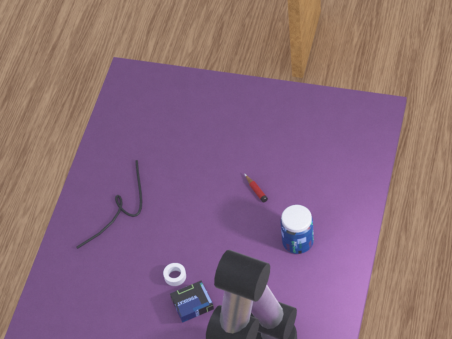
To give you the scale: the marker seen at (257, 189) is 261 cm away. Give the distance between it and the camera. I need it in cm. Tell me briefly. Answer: Relative to the camera, the marker seen at (257, 189) sits at a depth of 261 cm.
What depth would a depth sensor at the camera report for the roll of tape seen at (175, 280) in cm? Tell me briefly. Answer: The z-distance from the camera to the roll of tape seen at (175, 280) is 249 cm.
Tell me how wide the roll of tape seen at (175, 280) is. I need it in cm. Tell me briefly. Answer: Width-wise, the roll of tape seen at (175, 280) comes in at 5 cm.
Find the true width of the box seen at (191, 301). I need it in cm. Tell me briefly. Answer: Measured across, the box seen at (191, 301) comes to 7 cm.
